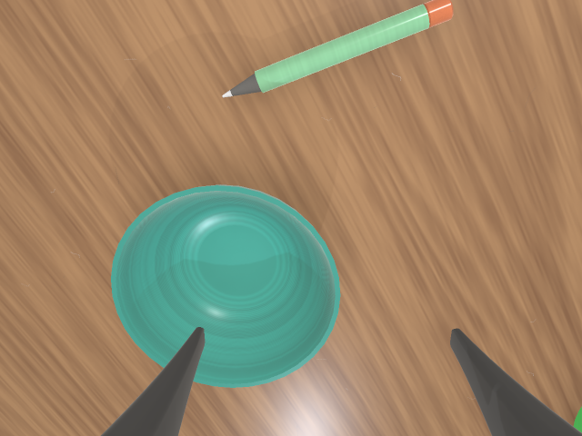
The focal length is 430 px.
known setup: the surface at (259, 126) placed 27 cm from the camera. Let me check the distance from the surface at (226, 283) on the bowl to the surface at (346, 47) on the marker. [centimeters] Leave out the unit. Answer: 17.4
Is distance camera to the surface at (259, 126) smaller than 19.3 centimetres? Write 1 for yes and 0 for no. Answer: 0
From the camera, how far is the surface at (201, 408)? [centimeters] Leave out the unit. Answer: 35
